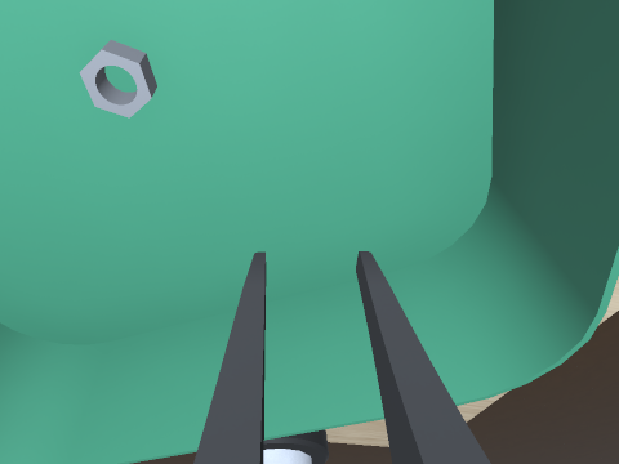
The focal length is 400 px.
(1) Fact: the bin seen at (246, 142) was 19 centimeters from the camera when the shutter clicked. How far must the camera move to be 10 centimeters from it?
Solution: 9 centimeters
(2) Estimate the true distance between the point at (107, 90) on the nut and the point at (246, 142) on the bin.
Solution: 6.4 centimeters
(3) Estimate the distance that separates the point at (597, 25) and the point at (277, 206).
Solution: 14.8 centimeters
